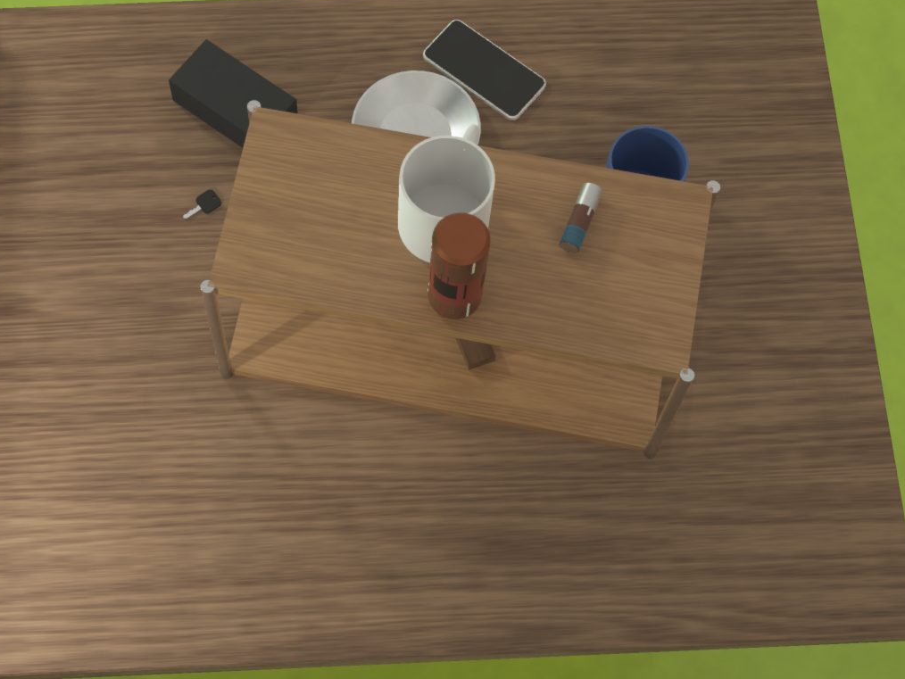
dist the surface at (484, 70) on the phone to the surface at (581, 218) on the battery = 0.41 m
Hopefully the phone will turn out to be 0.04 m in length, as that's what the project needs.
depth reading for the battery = 1.69 m
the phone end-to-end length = 0.14 m
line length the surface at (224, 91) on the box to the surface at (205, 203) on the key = 0.13 m
